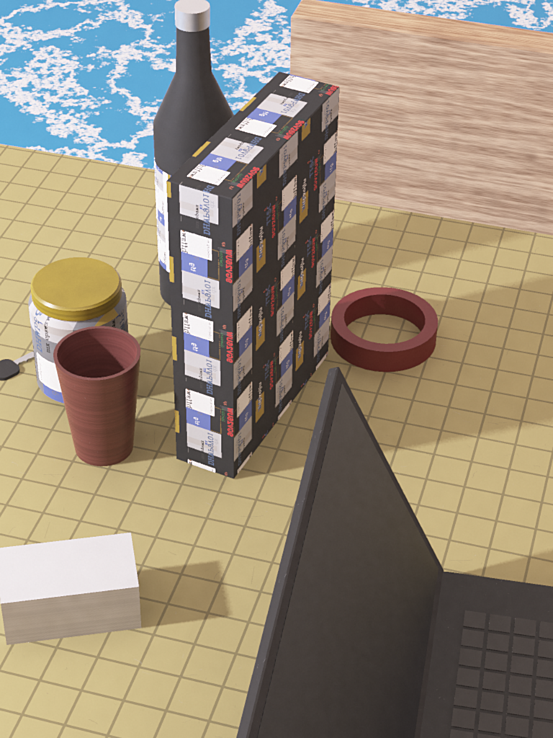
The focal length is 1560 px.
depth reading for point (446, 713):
1116 mm
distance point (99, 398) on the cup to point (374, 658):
347 mm
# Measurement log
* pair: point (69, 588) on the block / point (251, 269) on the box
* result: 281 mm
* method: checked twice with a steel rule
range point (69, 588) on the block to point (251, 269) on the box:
281 mm
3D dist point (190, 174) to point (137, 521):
296 mm
